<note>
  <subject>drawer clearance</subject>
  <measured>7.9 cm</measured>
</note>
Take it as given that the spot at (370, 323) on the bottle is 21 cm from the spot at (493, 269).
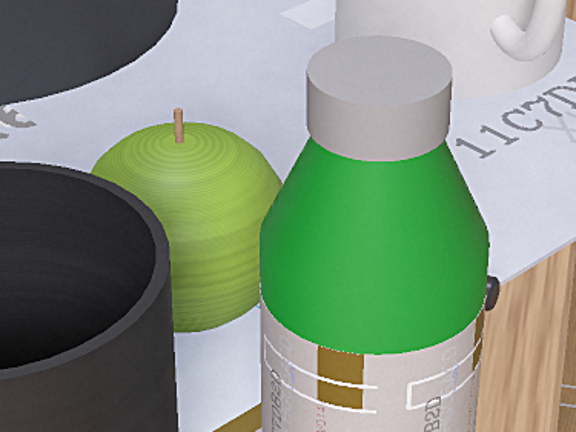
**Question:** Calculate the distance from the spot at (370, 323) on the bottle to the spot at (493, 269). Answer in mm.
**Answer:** 210 millimetres

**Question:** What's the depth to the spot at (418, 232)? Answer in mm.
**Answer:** 416 millimetres

